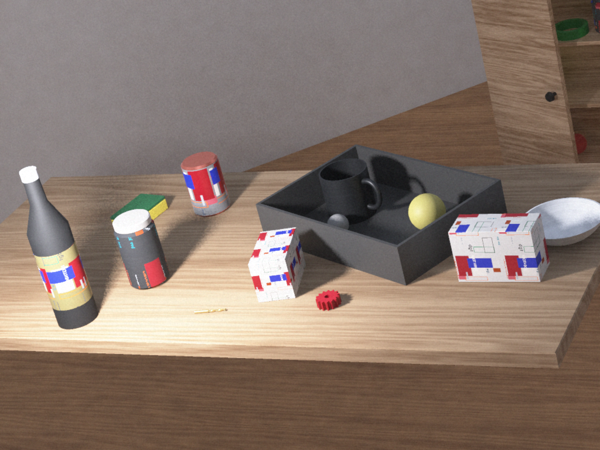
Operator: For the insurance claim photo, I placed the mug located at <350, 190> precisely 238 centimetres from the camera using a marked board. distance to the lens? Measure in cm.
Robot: The depth of the mug located at <350, 190> is 238 centimetres.
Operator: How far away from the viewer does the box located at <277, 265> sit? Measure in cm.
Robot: Measured from the camera, the box located at <277, 265> is 223 centimetres away.
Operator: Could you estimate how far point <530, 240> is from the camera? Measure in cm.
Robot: The distance between the lens and point <530, 240> is 211 centimetres.
